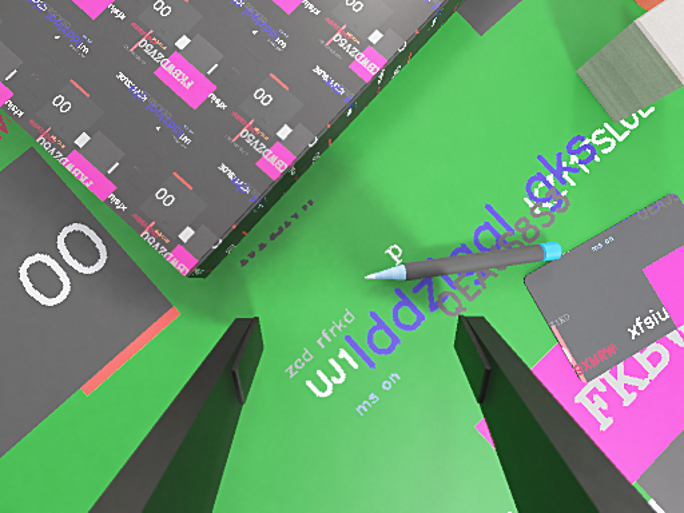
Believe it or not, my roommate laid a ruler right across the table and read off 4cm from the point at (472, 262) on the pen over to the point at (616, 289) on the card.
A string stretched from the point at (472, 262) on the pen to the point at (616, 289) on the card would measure 4cm.
